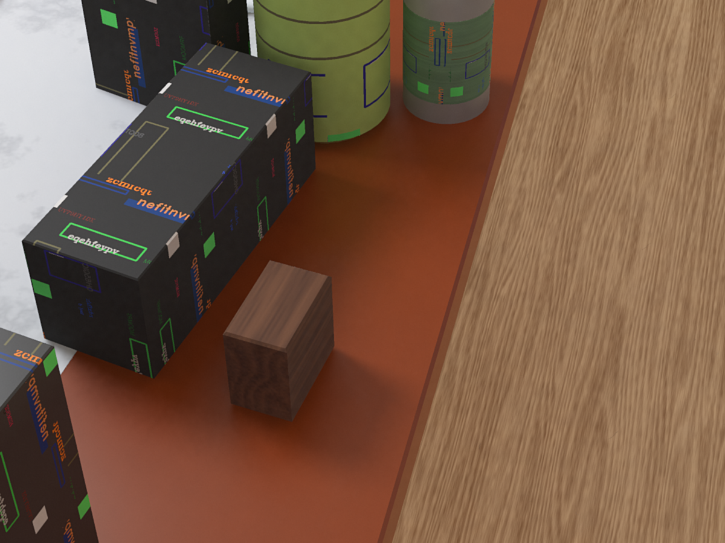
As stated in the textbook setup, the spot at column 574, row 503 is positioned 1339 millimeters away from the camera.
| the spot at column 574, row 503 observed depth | 1339 millimeters |
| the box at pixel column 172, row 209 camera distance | 599 millimeters |
